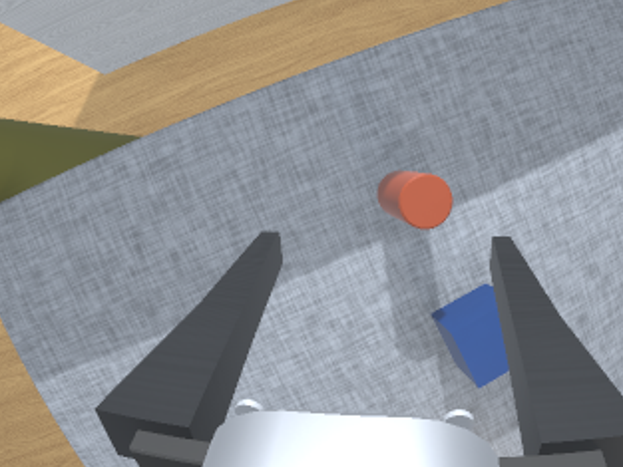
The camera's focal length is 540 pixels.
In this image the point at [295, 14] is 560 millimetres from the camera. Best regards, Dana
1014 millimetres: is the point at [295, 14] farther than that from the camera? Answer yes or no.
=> No
